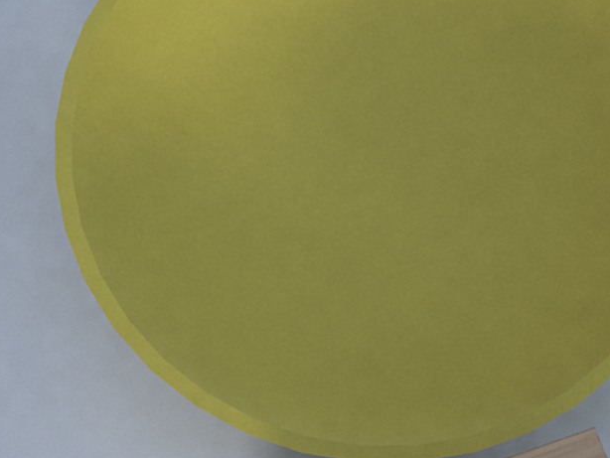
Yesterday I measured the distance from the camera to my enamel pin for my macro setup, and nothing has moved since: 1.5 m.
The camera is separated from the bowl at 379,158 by 0.68 m.
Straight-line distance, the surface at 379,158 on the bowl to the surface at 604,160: 0.04 m.
